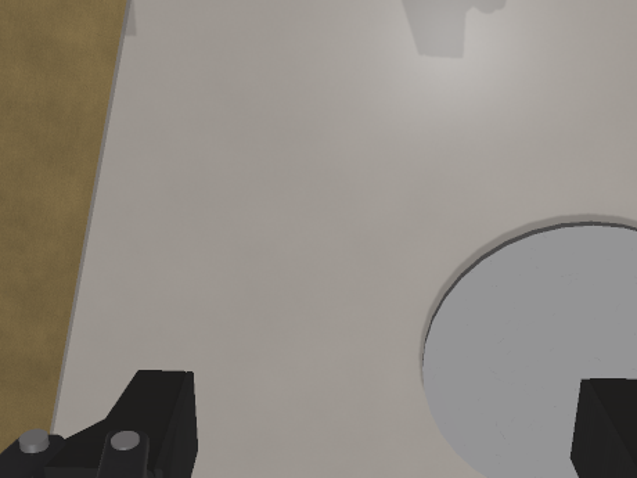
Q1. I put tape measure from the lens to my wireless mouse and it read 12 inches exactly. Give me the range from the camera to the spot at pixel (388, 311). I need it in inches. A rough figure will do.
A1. 10 inches from the camera.

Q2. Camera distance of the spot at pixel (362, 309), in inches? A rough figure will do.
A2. Somewhere near 10 inches.

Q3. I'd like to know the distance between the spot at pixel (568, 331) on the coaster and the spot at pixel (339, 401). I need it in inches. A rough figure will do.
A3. Close to 3 inches.

